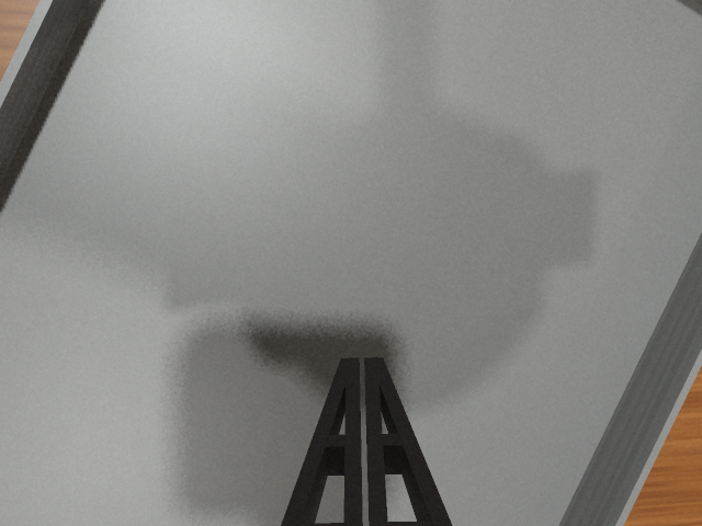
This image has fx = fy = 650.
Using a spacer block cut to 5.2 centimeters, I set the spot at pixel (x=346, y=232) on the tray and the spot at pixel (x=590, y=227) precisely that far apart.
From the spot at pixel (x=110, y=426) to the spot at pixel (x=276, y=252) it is 4.6 centimeters.
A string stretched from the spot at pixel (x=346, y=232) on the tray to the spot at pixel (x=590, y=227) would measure 5.2 centimeters.
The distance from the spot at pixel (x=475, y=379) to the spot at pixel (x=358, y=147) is 5.3 centimeters.
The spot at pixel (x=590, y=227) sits 13.6 centimeters from the camera.
